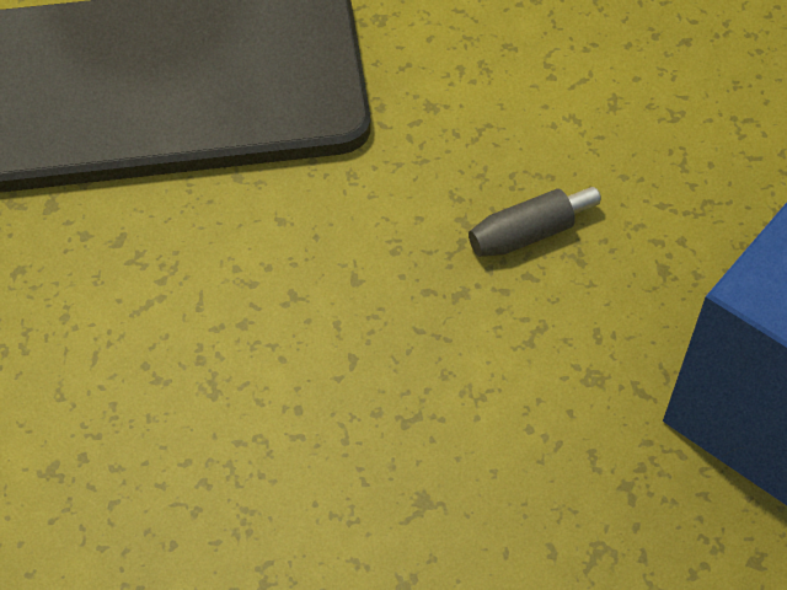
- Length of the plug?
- 40mm
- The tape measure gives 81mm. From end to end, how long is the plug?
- 81mm
